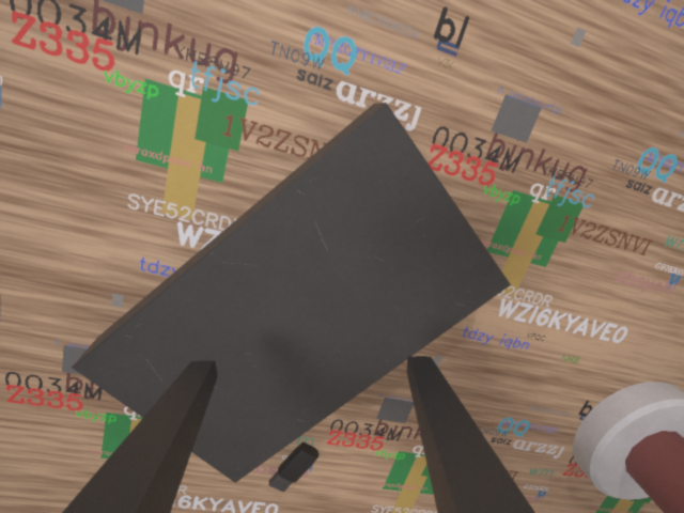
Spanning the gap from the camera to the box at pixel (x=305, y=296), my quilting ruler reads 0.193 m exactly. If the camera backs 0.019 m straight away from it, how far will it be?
0.212 m
